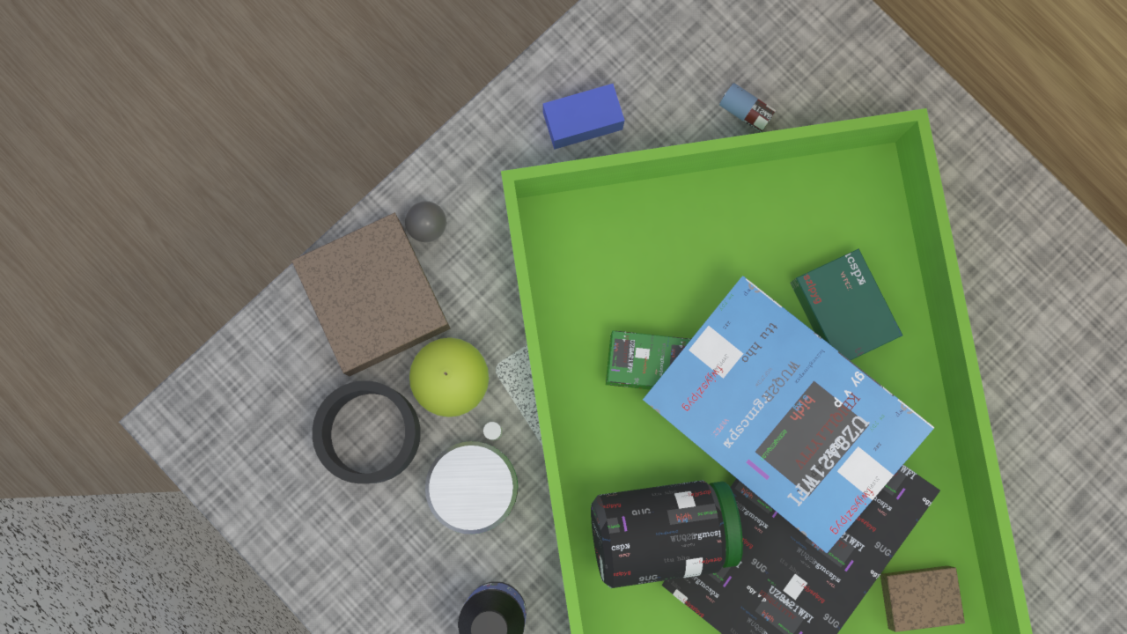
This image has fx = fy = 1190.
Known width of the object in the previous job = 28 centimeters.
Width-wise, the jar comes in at 8 centimeters.
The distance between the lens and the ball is 112 centimeters.
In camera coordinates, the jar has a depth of 101 centimeters.
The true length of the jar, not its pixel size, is 13 centimeters.
